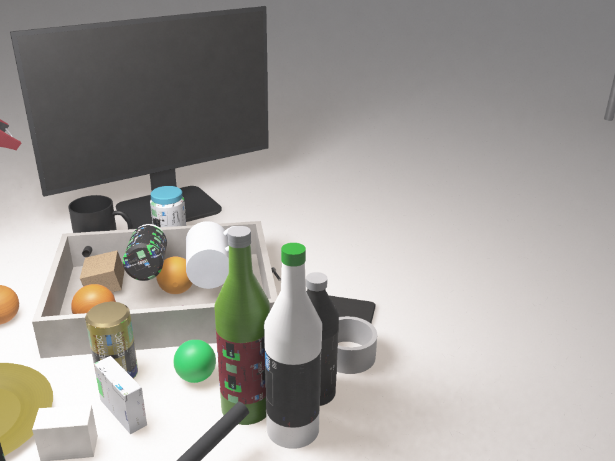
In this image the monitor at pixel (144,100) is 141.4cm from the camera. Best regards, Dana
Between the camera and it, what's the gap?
The range from the camera to the monitor at pixel (144,100) is 141.4cm.
